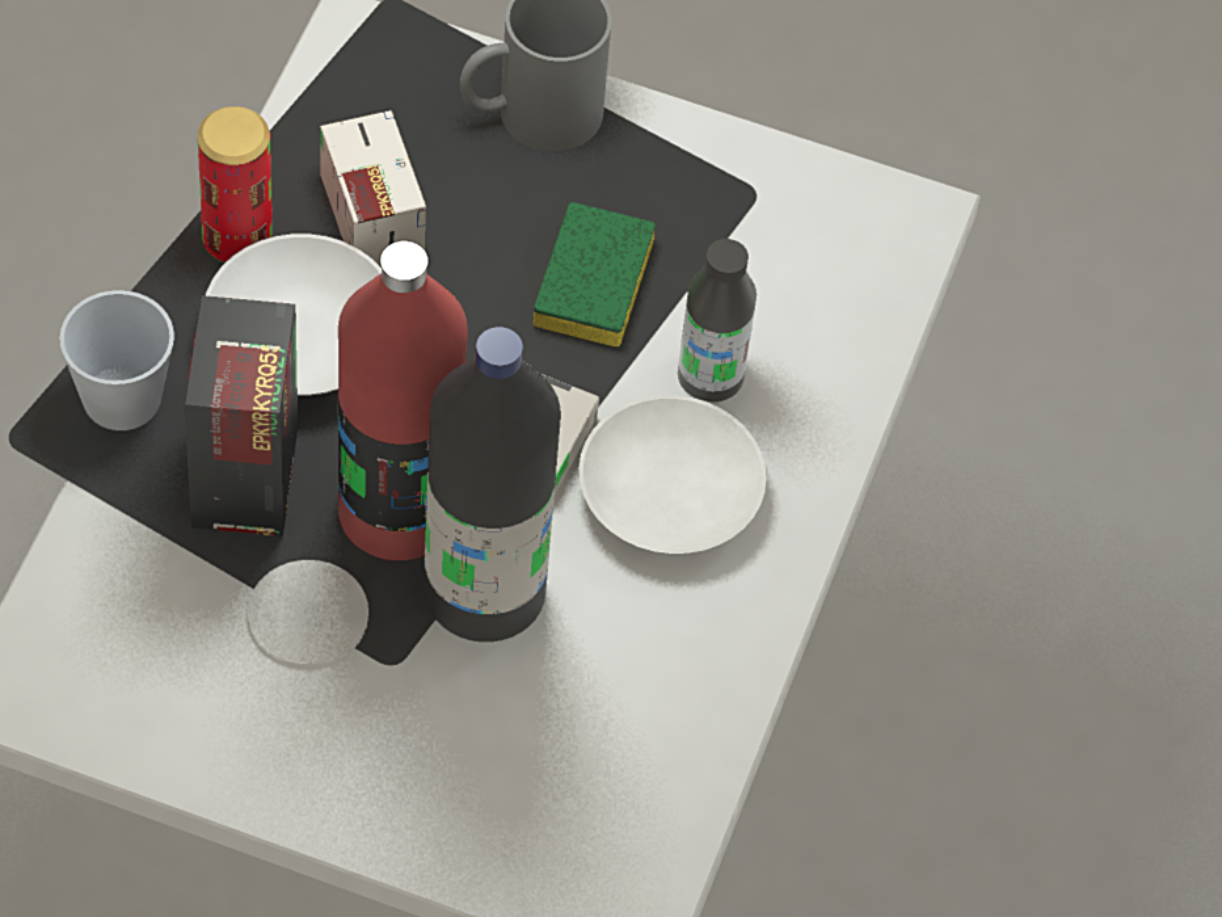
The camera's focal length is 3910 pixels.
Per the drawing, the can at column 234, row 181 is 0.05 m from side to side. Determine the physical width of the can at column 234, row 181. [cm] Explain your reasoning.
Actual size = 5.0 cm (from the question)
Answer: 5.0 cm
